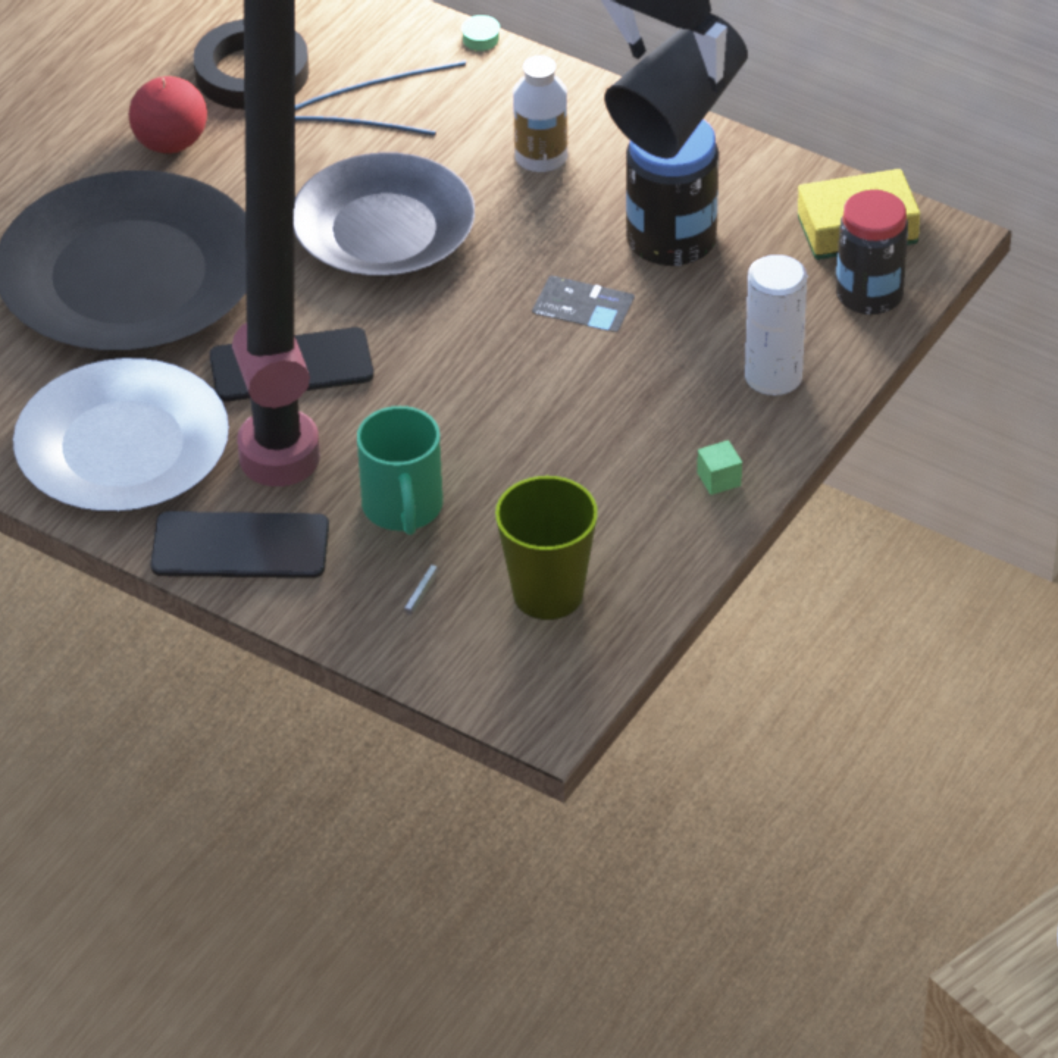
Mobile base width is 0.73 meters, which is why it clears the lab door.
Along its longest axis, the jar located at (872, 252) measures 0.12 meters.
